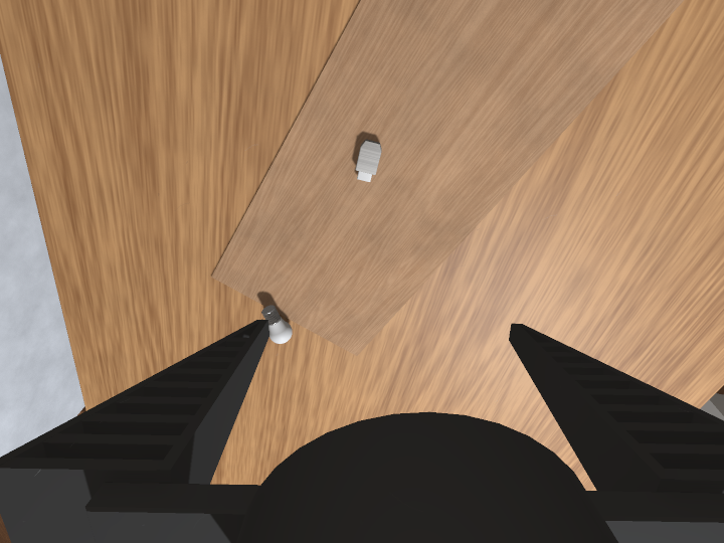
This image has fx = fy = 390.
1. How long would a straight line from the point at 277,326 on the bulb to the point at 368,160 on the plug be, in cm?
It's about 21.6 cm.
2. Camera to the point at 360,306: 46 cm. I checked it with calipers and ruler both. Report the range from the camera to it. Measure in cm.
From what you told me, 46 cm.
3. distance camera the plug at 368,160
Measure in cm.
36.1 cm.
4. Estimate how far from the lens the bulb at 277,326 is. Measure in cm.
The depth is 45.7 cm.
